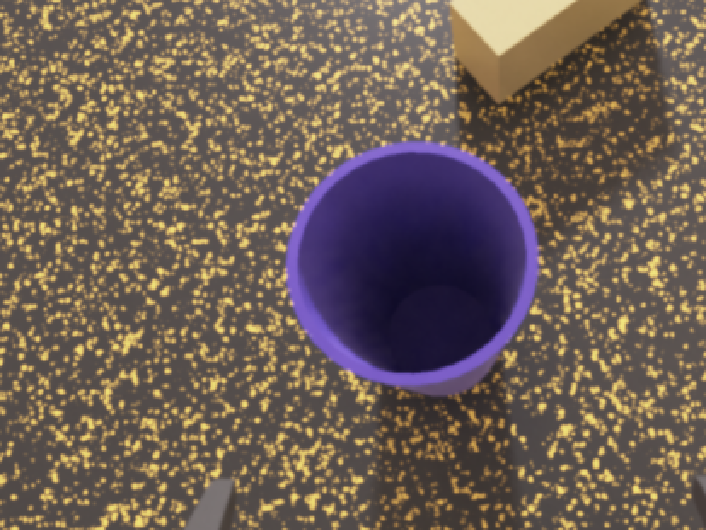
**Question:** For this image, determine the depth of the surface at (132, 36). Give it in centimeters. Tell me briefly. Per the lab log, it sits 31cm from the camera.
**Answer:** From what you told me, 31cm.

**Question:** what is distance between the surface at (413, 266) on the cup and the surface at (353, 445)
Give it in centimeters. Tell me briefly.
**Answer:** 6cm

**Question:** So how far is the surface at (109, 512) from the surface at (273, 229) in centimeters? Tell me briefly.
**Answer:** It comes to 11cm.

